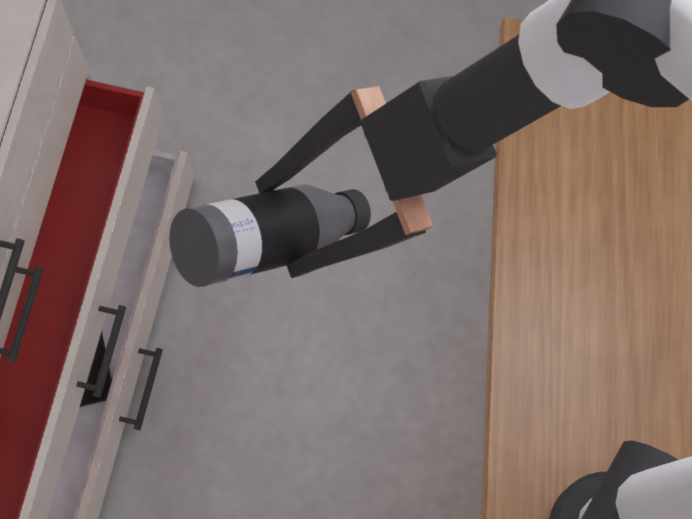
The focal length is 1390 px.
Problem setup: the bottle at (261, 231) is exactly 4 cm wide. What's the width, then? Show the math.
True size = 4.0 cm, as given
There's nothing to calculate: the width is 4.0 cm.
